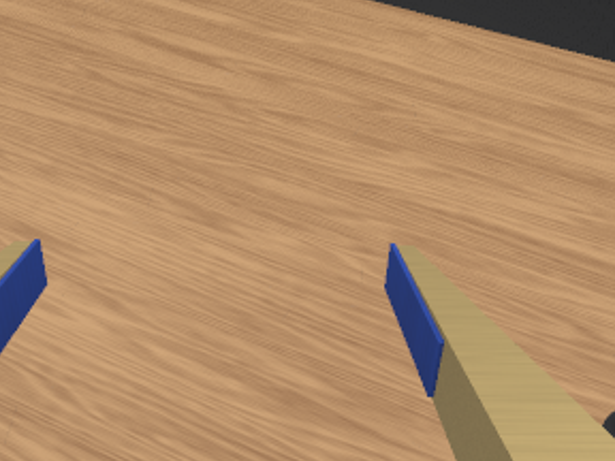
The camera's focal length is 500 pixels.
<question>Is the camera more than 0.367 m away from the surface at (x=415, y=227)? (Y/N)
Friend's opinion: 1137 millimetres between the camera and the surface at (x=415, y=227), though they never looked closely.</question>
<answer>Y.</answer>
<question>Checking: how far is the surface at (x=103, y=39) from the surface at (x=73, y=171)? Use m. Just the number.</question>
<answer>0.21</answer>
